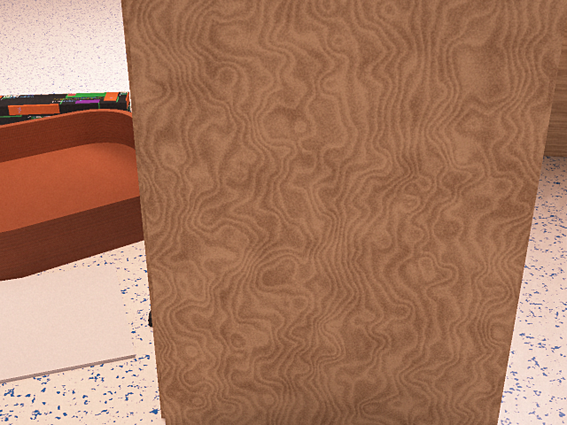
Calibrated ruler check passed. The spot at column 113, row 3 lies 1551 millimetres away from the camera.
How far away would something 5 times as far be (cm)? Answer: 775.5
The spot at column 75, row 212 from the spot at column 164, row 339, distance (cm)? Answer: 18.8
